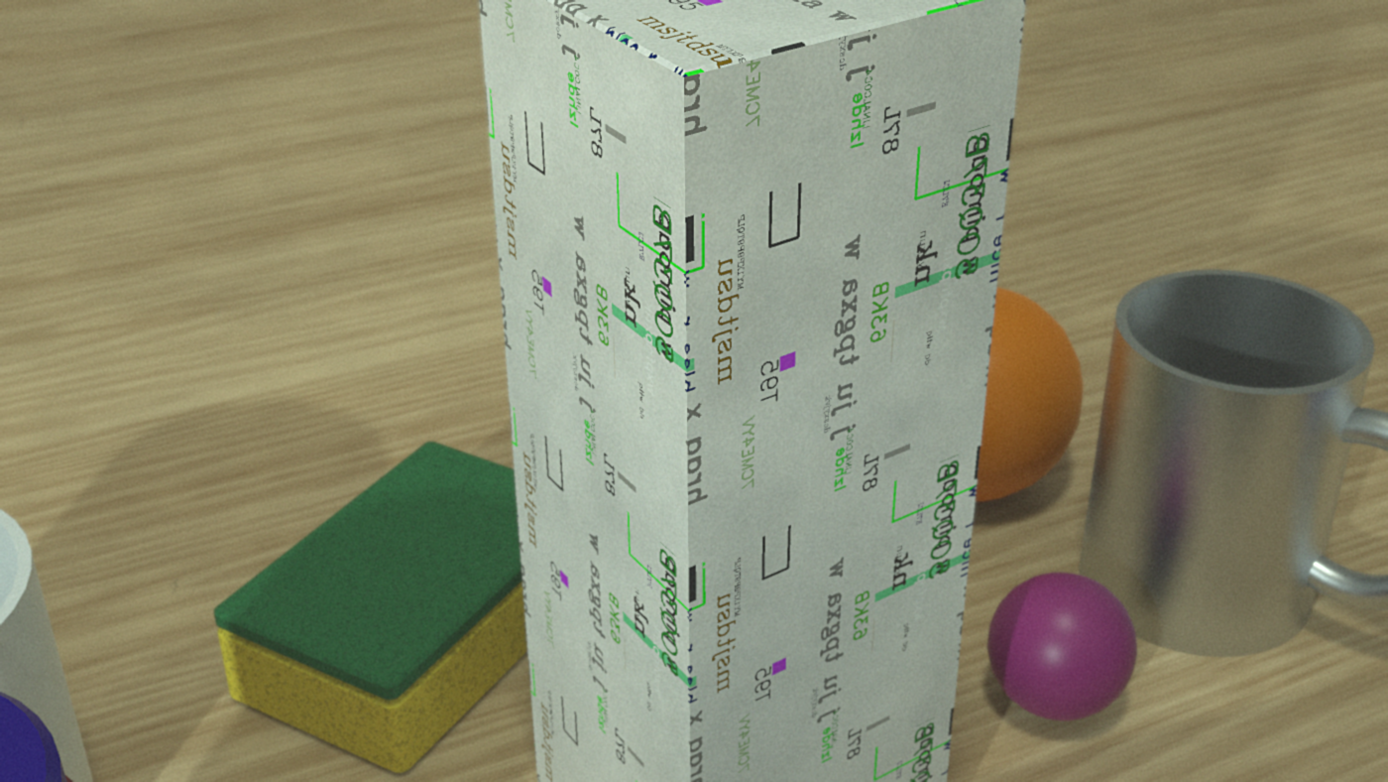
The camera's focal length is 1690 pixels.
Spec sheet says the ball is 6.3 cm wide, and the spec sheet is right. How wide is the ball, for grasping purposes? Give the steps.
True span = 6.3 cm, as given
So the width is 6.3 cm.
